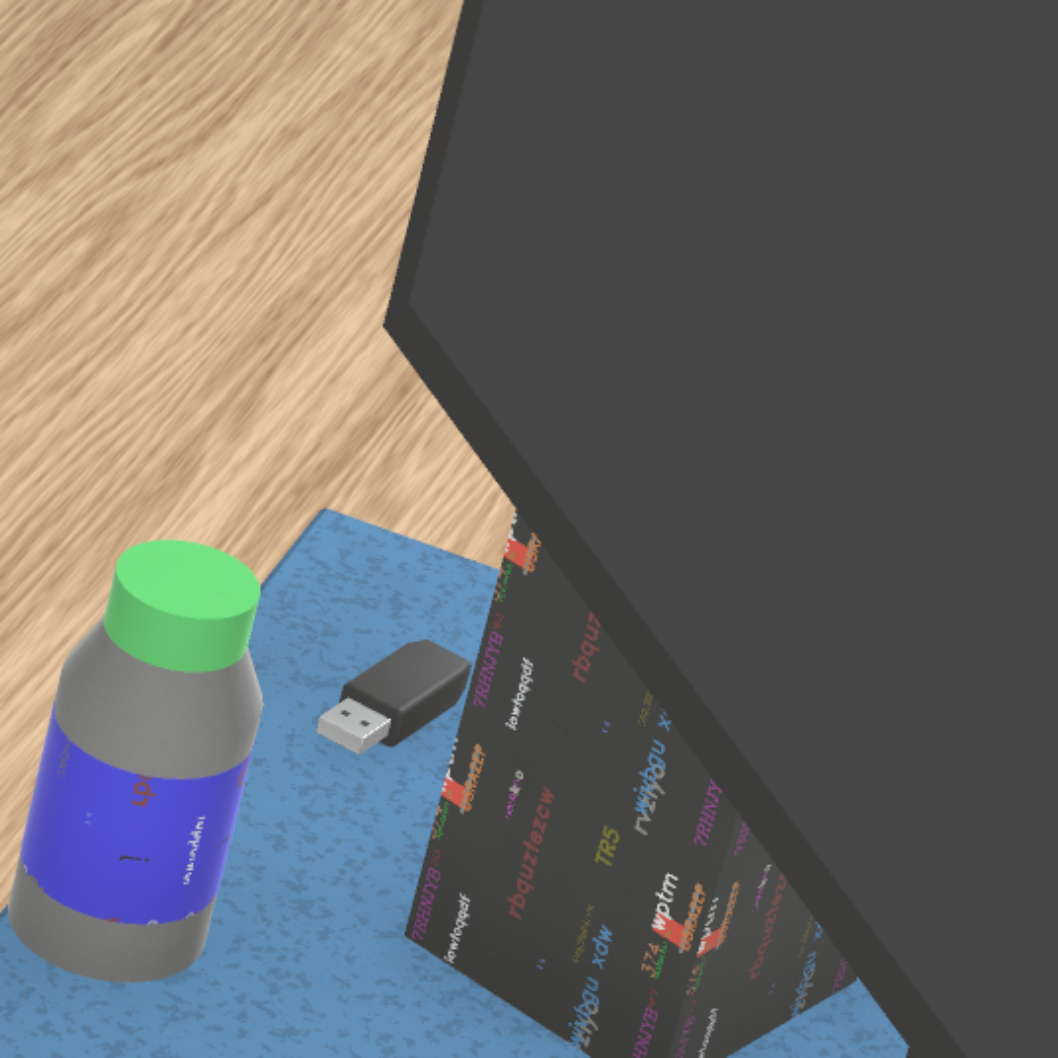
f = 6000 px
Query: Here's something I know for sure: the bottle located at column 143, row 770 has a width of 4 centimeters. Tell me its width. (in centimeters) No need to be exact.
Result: 4 centimeters
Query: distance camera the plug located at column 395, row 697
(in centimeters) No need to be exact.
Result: 131 centimeters
